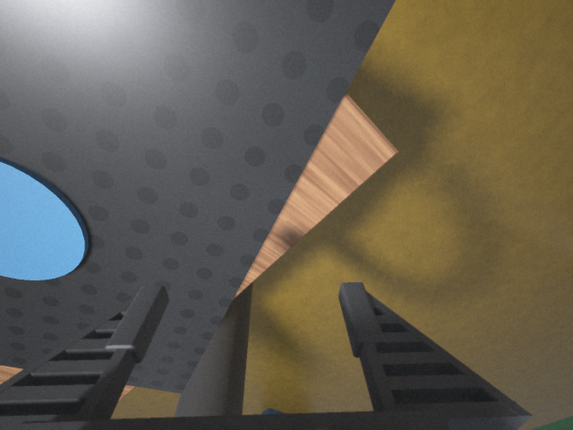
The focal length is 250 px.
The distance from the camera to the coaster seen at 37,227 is 161 mm.
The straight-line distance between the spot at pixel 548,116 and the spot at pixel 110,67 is 1458 mm.
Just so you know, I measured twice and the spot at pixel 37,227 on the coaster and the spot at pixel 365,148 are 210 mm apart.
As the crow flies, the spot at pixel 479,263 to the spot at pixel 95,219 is 1753 mm.
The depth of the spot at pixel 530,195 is 1194 mm.
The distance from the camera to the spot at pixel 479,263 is 1416 mm.
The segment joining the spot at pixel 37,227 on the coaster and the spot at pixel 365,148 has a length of 210 mm.
